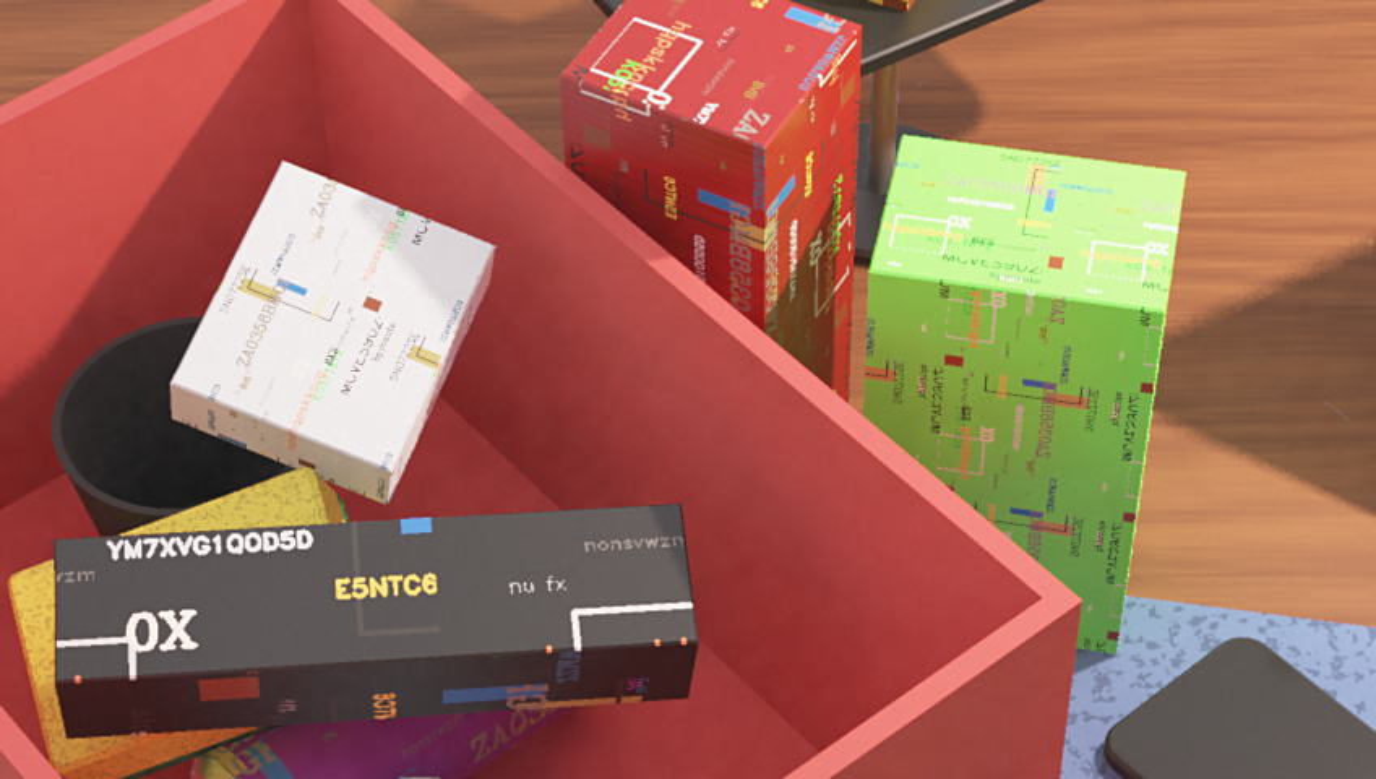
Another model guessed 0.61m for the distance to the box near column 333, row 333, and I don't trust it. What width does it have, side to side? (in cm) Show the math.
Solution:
Distance ≈ 97.0 cm
Opposite edges: (223, 281), (443, 382)
Size in the image = √((443 - 223)² + (382 - 281)²) = 242 px
Focal length ≈ 3060 px
Physical size = distance · size in the image / focal length = 97.0 · 242 / 3060 = 7.7 cm
